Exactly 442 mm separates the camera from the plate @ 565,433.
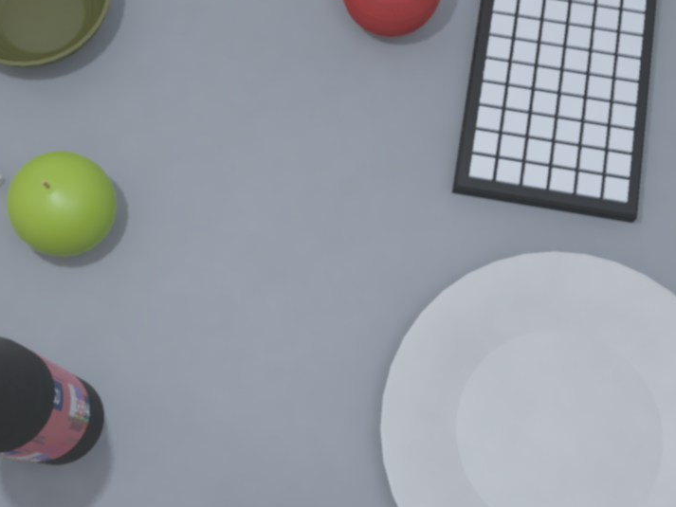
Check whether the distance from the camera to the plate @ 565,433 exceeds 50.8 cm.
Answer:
nope
